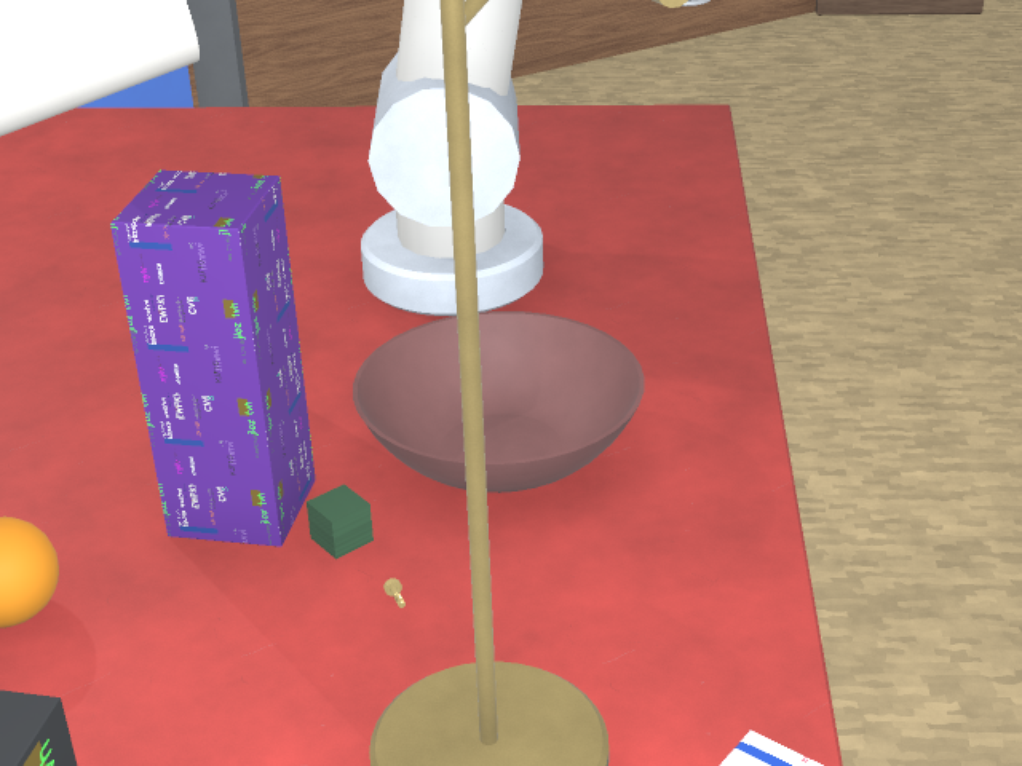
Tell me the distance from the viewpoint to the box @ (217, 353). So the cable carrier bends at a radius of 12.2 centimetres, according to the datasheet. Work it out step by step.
Physical span: about 9.4 cm
Edge pixels: (138, 368), (299, 349)
Span in pixels = sqrt((299 - 138)^2 + (368 - 349)^2) = 162 px
Focal length: about 1520 px
Distance = focal length * physical span / span in pixels = 1520 * 9.4 / 162 = 88.2 cm
